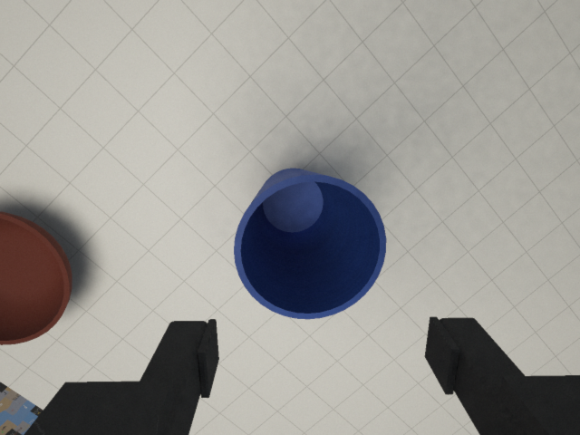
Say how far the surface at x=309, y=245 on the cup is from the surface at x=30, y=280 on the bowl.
19.1 cm
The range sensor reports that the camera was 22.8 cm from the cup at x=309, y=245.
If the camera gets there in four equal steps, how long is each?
5.7 cm
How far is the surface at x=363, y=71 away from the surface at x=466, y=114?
7.6 cm
